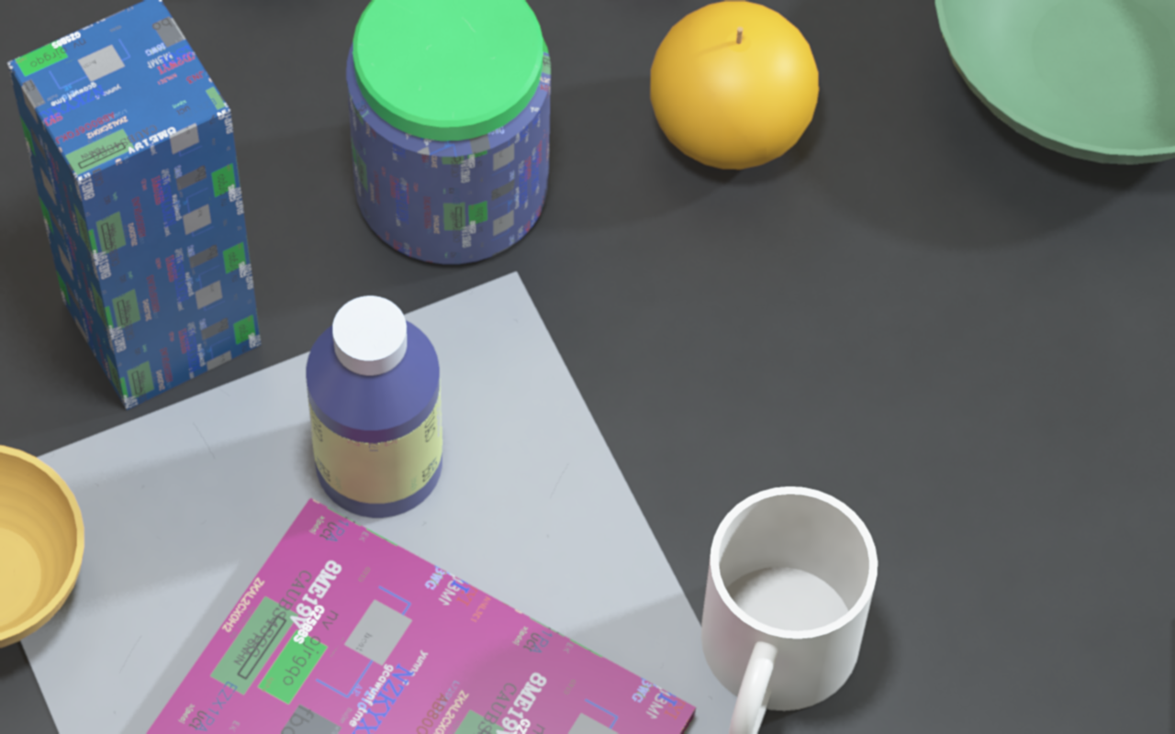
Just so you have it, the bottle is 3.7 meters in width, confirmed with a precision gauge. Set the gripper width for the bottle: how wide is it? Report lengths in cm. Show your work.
3.7 meters can't be right, so I'll go by the picture.
Distance ≈ 140.5 cm
Edges: (309, 411), (440, 403)
Size in the image = √((440 − 309)² + (411 − 403)²) = 131 px
Focal length ≈ 3340 px
Real size = distance × size in the image ÷ focal length = 140.5 × 131 ÷ 3340 = 5.5 cm
